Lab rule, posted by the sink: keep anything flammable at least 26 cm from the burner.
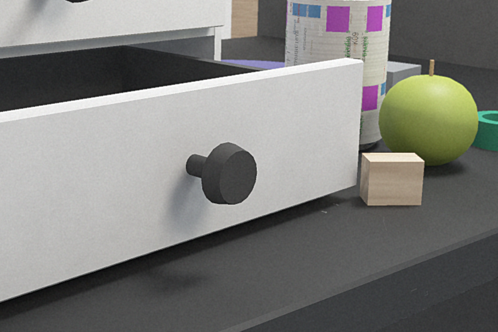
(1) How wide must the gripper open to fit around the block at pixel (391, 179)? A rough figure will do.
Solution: Probably around 3 cm.
